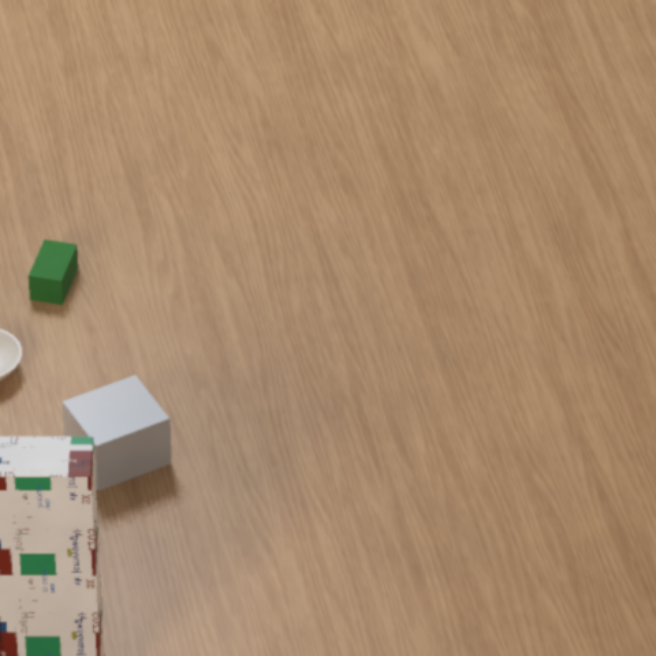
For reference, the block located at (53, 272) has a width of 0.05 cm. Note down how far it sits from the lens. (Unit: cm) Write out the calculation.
0.05 cm can't be right, so I'll go by the picture.
Actual size ≈ 4.8 cm
Endpoints: (31, 268), (74, 275)
Size in the image = √((74 - 31)² + (275 - 268)²) = 44 px
Focal length ≈ 4390 px
Depth = focal length × actual size / size in the image = 4390 × 4.8 / 44 = 478.9 cm
